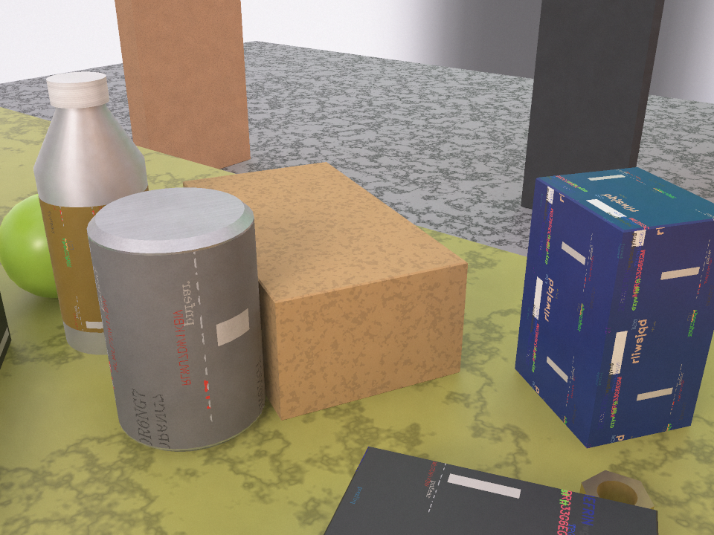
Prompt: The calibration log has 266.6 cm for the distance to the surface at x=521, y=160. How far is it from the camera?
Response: 266.6 cm.

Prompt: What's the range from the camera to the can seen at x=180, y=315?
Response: 26.2 cm.

